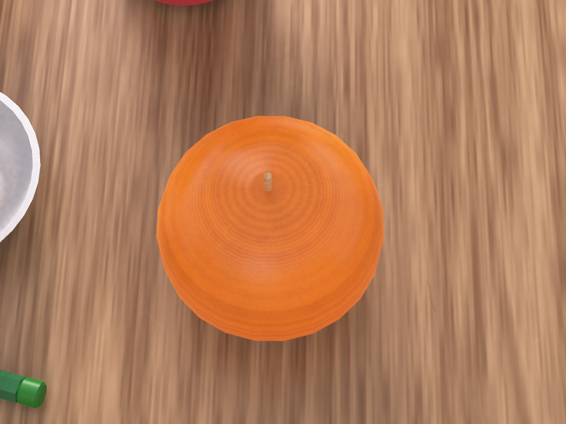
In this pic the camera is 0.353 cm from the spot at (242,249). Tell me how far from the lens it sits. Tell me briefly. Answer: About 0.353 meters, going by the photo. Is 0.353 cm a typo?
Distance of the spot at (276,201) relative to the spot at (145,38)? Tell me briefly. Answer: I'd say 0.148 meters.
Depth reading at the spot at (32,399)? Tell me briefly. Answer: Depth: 0.399 meters.
